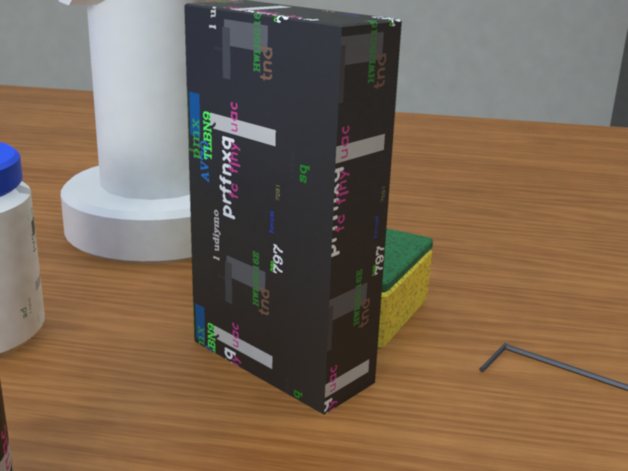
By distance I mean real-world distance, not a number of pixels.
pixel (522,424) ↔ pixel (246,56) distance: 196 mm
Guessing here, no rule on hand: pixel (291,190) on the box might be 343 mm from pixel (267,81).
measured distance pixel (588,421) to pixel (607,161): 451 mm
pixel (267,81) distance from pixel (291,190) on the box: 44 mm
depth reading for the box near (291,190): 309 mm
